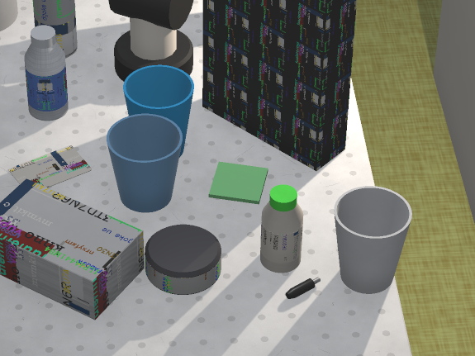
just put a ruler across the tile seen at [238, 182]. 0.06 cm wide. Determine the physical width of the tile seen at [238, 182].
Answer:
It looks closer to 0.06 m, so I'd double-check that 0.06 cm.
